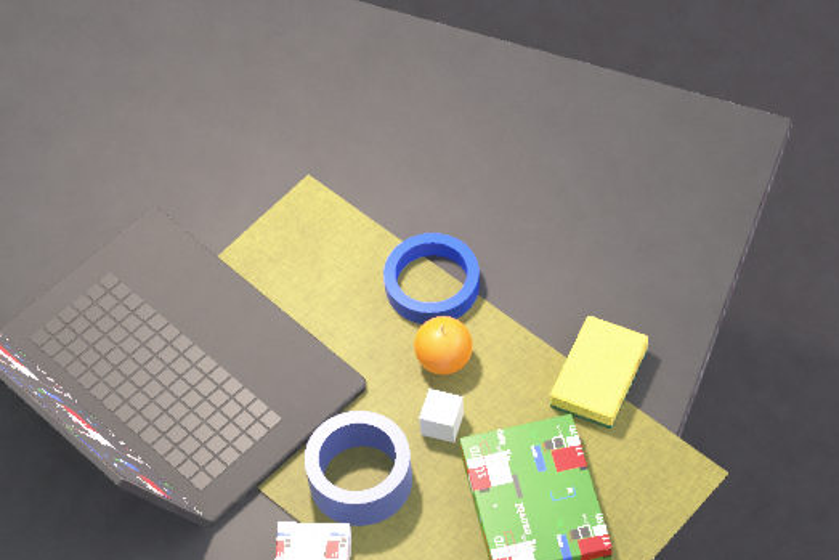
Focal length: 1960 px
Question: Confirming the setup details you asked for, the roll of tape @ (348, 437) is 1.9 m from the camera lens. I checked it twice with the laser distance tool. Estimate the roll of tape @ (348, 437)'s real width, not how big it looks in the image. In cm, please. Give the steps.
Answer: Distance = 190.0 cm, as given
Edge pixels: (309, 478), (410, 458)
Apparent size = sqrt((410 - 309)^2 + (478 - 458)^2) = 103 px
Physical size = distance * apparent size / focal length = 190.0 * 103 / 1960 = 10.0 cm
